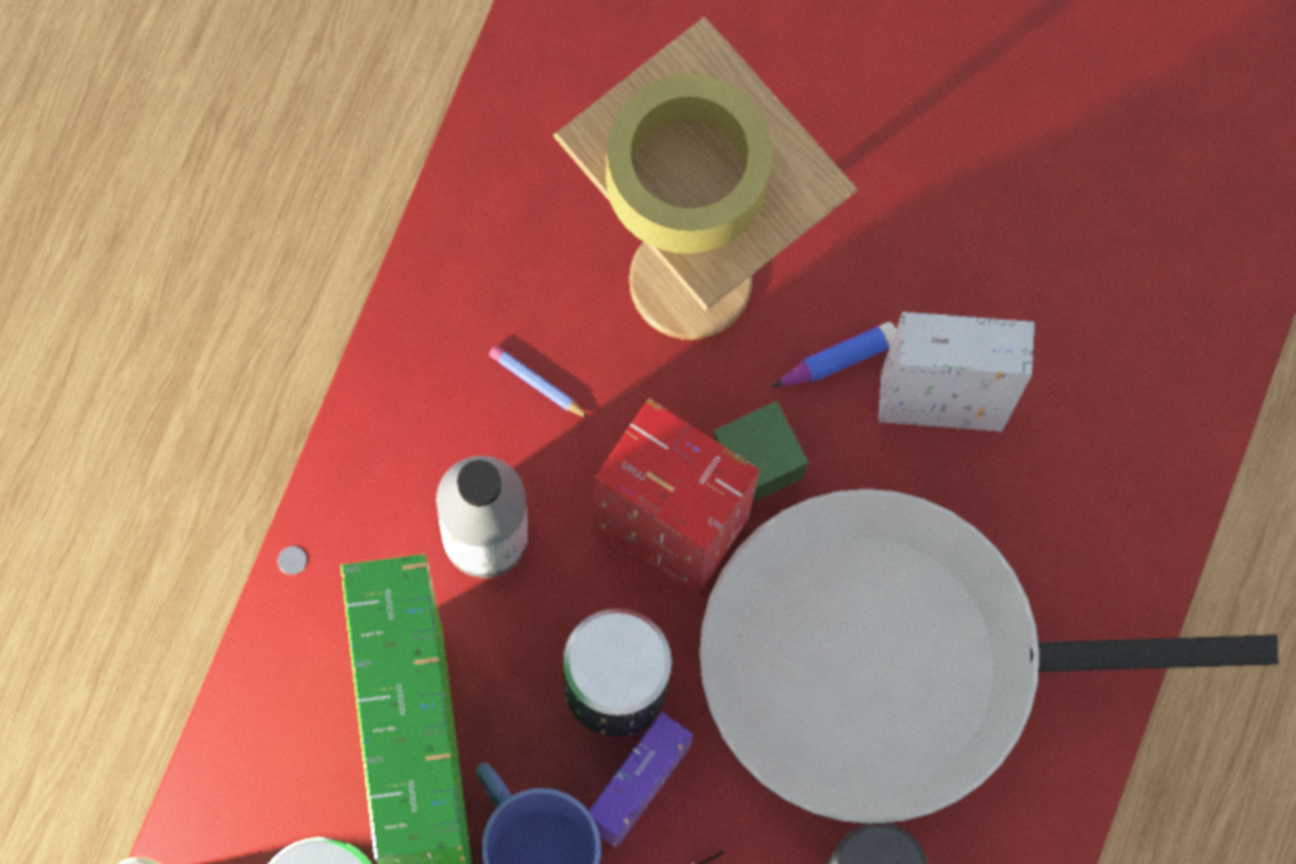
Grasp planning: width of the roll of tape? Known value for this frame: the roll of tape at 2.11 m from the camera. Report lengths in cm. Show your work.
Depth = 211.0 cm (given)
Edge pixels: (608, 163), (770, 163)
Size in pixels = 770 − 608 = 162 px
Focal length ≈ 3270 px
Actual size = depth × size in pixels ÷ focal length = 211.0 × 162 ÷ 3270 = 10.5 cm
